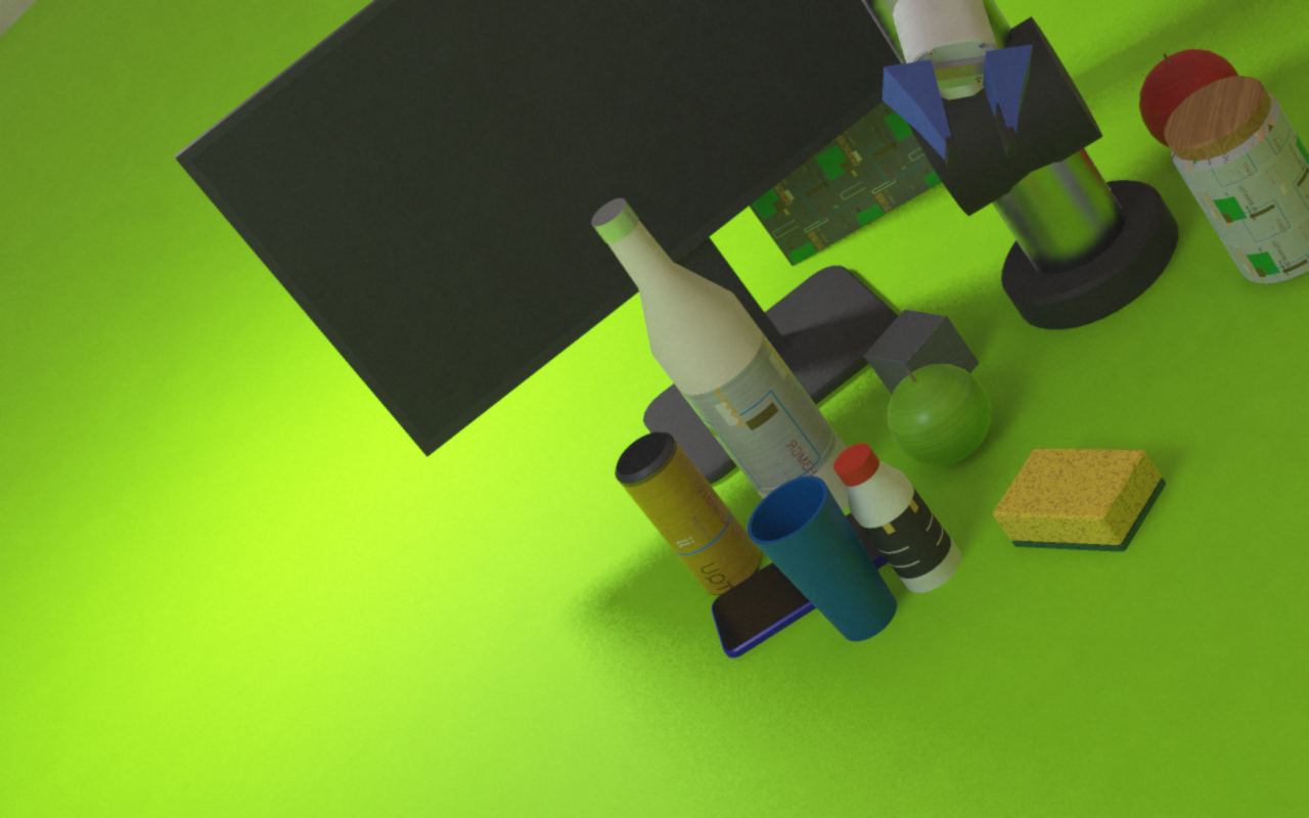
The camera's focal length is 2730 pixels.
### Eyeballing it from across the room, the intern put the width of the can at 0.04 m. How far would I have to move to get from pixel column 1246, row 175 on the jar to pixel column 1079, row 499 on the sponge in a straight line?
Around 0.26 m

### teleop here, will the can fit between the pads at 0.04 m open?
No

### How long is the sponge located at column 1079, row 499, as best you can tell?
Around 0.11 m

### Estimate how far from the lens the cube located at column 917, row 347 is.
Around 2.1 m

